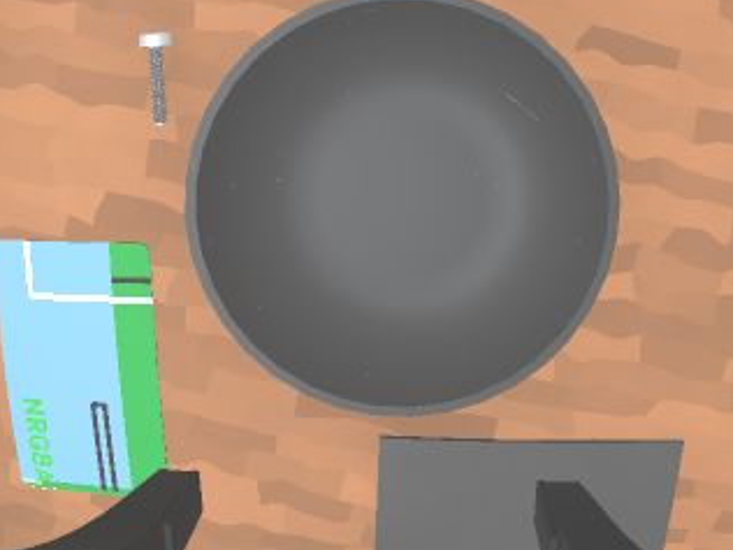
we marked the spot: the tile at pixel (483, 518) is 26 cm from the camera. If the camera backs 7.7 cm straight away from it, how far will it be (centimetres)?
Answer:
33.7 cm
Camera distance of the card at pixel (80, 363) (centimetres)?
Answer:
25.4 cm
